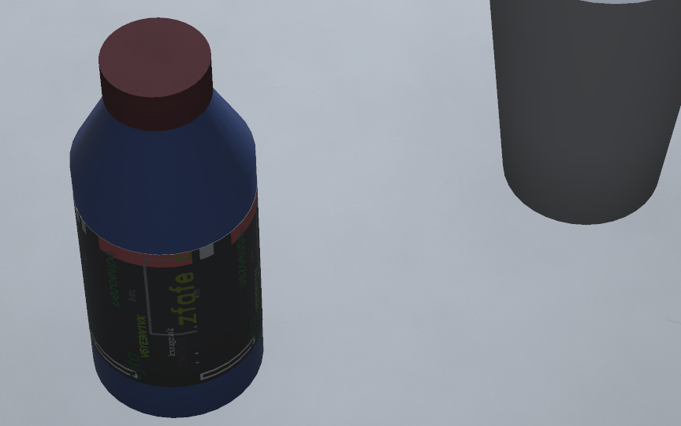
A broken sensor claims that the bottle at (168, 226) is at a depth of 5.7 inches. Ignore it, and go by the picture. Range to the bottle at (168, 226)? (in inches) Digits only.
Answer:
26.5
